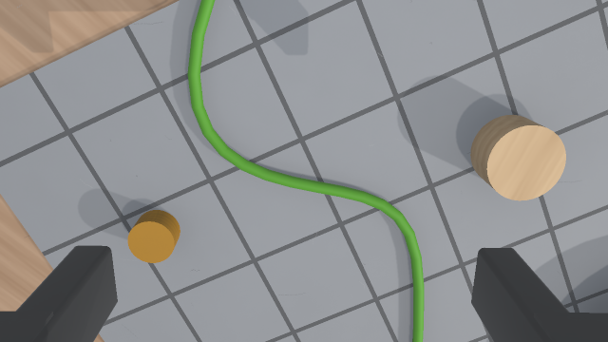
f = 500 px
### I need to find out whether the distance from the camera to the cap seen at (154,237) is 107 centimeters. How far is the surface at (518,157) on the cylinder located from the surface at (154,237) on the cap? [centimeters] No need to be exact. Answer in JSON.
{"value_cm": 20}

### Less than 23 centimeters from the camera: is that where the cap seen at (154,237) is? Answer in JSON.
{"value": false}

